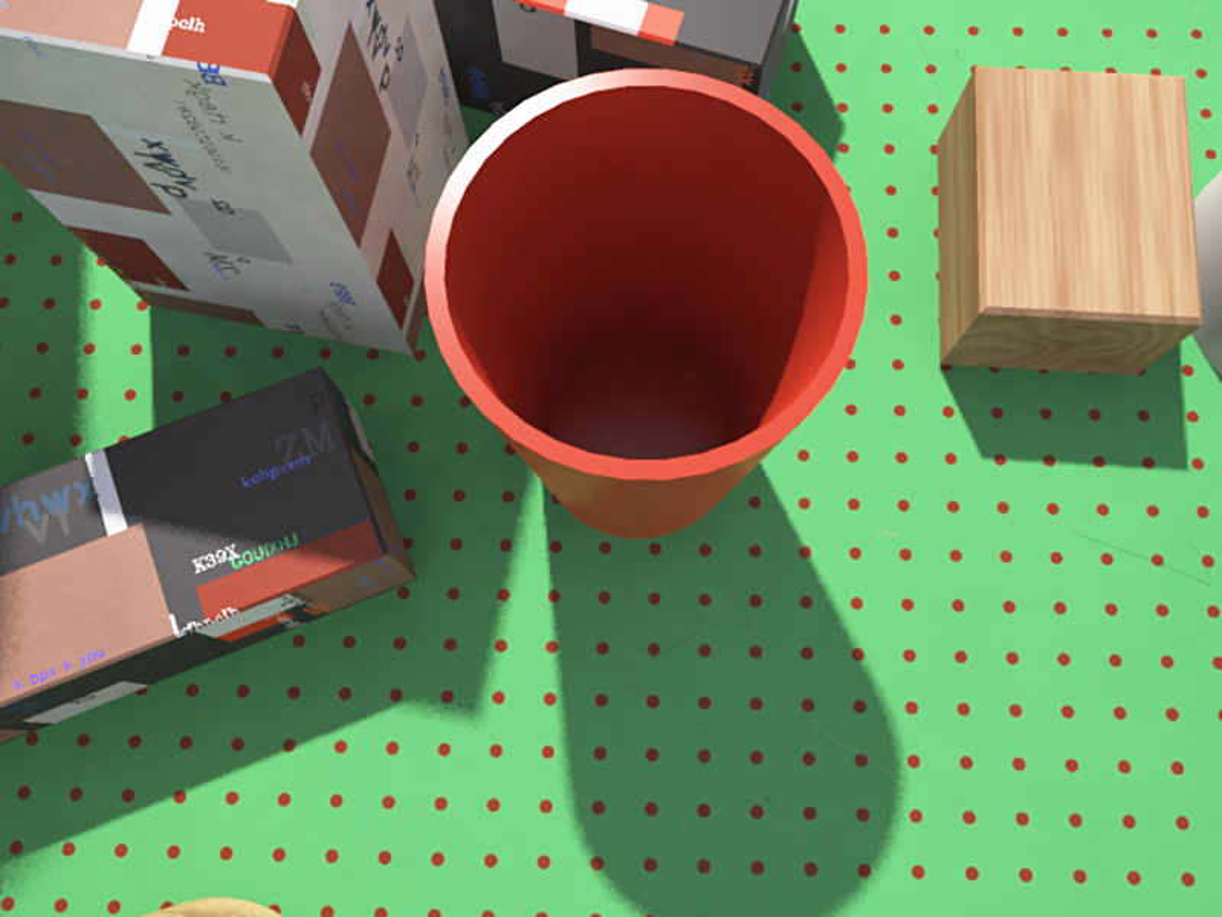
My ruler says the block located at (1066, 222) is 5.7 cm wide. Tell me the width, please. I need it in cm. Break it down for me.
Actual span = 5.7 cm (given)
There's nothing to calculate: the width is 5.7 cm.
